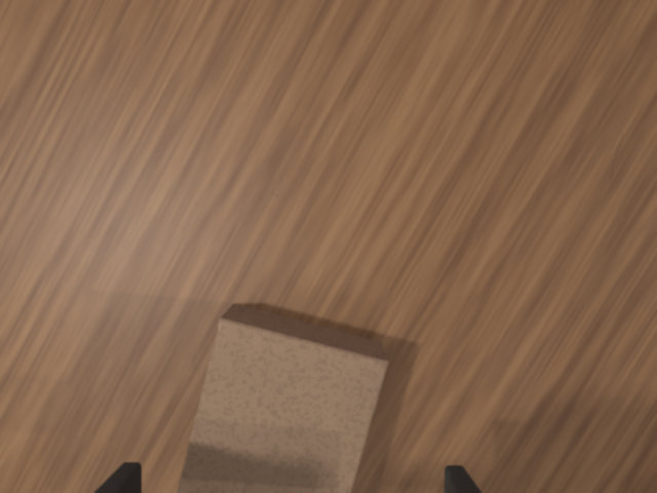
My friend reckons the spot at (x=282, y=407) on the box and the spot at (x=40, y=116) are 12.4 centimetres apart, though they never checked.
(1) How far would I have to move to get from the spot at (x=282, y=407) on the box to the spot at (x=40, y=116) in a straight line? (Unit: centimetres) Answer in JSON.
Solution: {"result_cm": 15.5}
